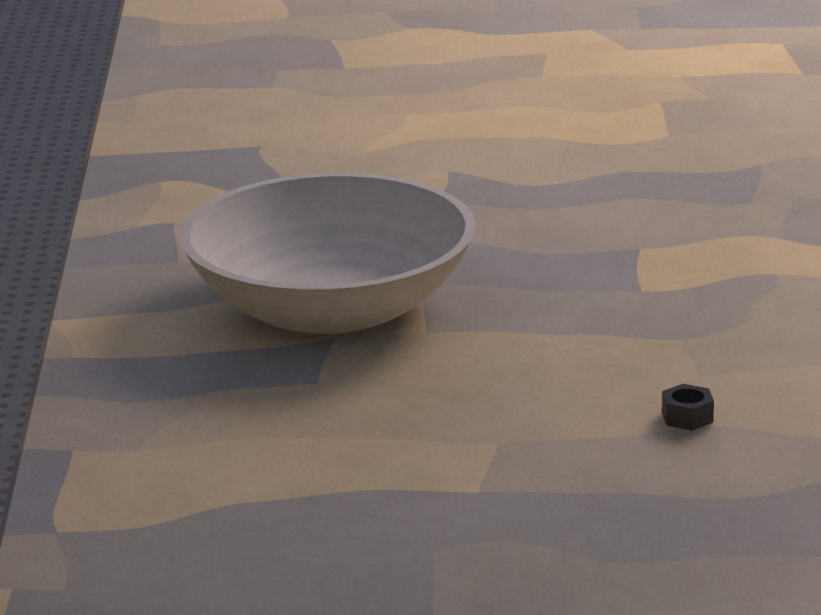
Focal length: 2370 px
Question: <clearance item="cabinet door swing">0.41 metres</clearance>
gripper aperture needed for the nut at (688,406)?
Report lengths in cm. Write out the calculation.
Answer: Depth ≈ 63.2 cm
Endpoints: (661, 406), (713, 406)
Apparent size = 713 - 661 = 52 px
Actual size = depth * apparent size / focal length = 63.2 * 52 / 2370 = 1.4 cm
